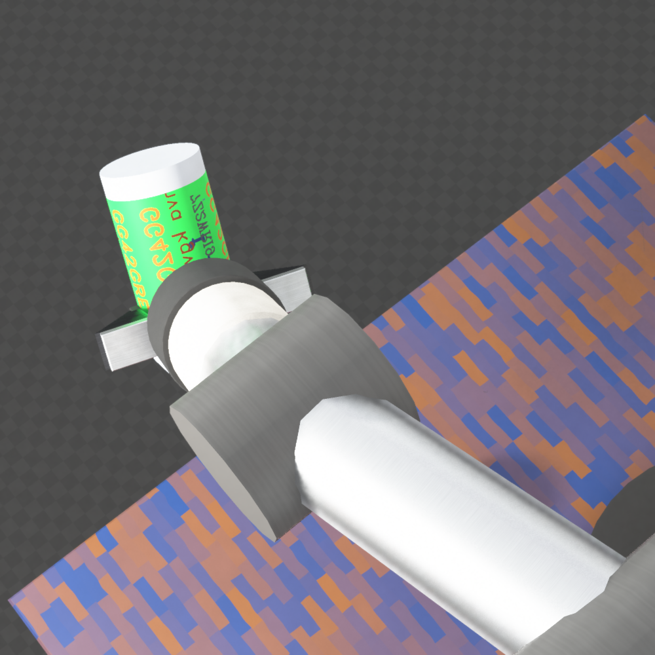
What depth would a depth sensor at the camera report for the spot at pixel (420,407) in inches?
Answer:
Somewhere near 53.1 inches.
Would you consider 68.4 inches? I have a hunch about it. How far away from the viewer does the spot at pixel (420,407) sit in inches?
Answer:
That's 53.1 inches.
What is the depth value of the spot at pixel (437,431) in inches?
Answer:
It's 52.8 inches away.
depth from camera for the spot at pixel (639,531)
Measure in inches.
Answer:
50.5 inches from the camera.
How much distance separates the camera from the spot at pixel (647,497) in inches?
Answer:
I'd estimate 50.8 inches.
